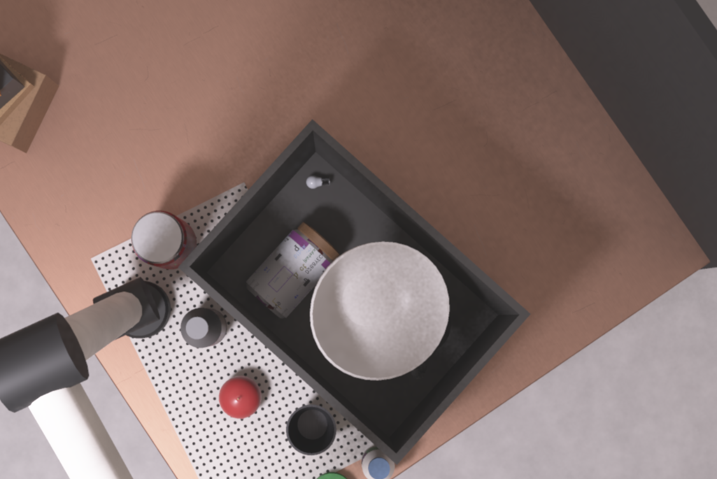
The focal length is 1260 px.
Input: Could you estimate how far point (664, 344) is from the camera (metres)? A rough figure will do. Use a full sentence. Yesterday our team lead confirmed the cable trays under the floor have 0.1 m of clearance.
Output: The camera sees point (664, 344) at a depth of 2.6 m.
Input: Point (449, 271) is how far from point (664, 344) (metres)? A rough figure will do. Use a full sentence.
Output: The distance from point (664, 344) to point (449, 271) is 0.9 m.
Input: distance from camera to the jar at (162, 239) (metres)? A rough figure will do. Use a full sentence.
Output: The range from the camera to the jar at (162, 239) is 1.7 m.
